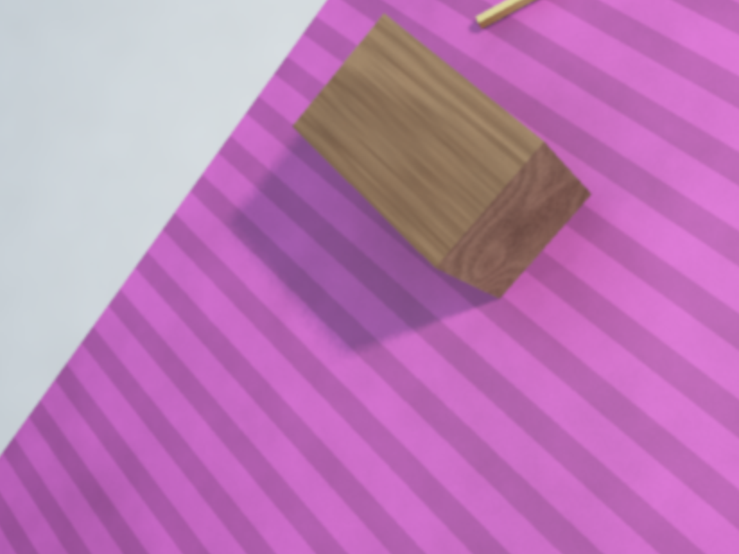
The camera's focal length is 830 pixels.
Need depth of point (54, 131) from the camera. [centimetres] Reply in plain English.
Close to 43.1 centimeters.

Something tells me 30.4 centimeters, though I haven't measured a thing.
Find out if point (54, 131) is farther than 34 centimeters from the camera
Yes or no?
Yes

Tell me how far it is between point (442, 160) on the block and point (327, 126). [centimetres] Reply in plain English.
Close to 4.6 centimeters.

